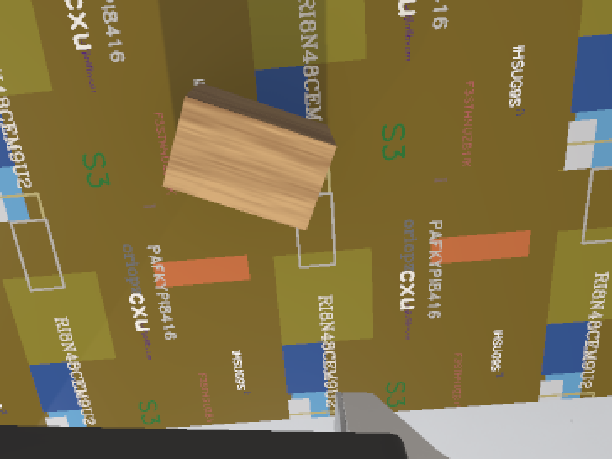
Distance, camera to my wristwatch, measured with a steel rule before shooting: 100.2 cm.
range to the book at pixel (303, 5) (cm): 17.1
